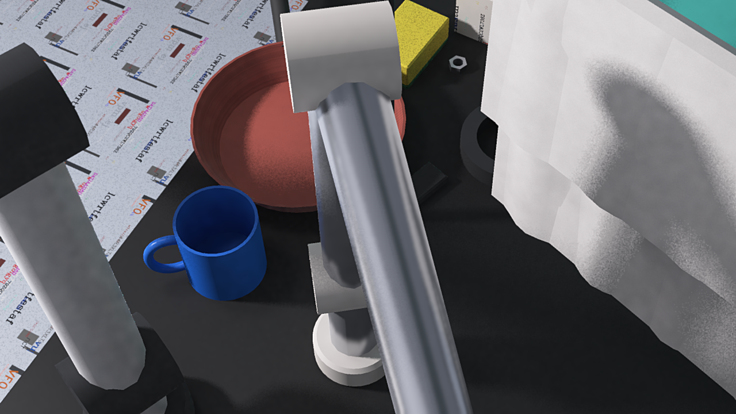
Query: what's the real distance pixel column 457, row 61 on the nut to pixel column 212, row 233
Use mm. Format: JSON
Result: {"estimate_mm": 369}
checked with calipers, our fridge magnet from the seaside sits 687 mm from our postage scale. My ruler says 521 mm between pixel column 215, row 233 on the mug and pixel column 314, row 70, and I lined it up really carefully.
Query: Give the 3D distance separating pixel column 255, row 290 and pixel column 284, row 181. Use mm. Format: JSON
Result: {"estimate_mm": 139}
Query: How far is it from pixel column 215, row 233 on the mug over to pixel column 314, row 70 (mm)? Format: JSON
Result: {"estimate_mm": 521}
